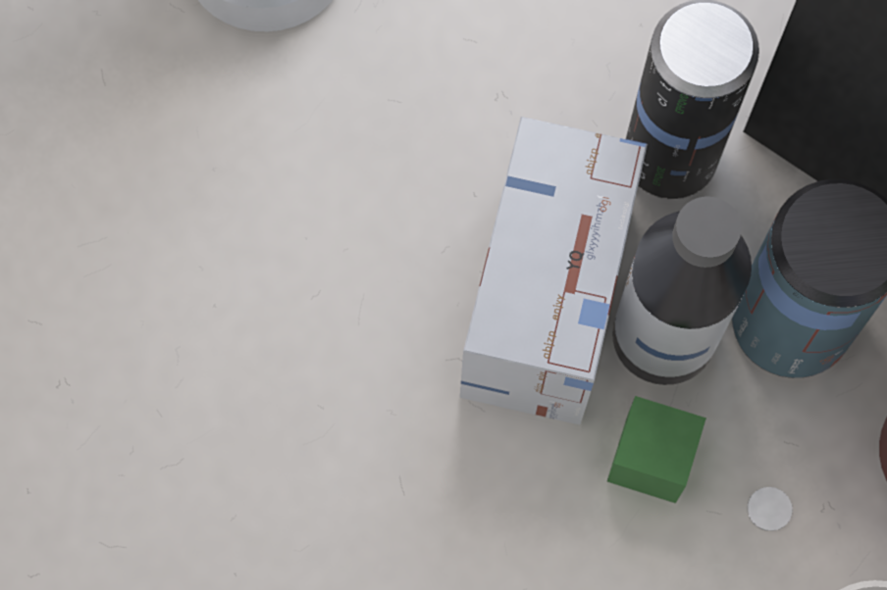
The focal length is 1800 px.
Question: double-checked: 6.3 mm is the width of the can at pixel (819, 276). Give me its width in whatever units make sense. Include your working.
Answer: 6.3 mm can't be right, so I'll go by the picture.
Distance ≈ 87.2 cm
Endpoints: (760, 250), (876, 308)
Span in the image = √((876 − 760)² + (308 − 250)²) = 130 px
Physical span = distance × span in the image / focal length = 87.2 × 130 / 1800 = 6.3 cm
